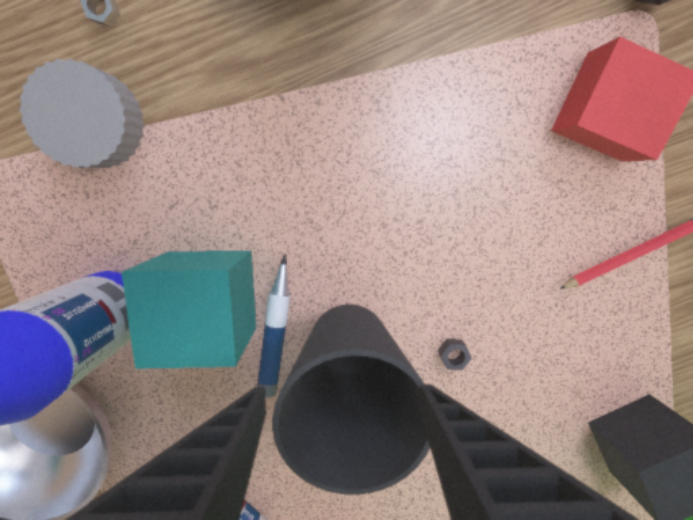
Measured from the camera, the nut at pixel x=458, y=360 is 27 cm away.
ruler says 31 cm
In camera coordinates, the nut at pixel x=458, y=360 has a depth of 31 cm.
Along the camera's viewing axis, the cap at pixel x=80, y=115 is 25 cm out.
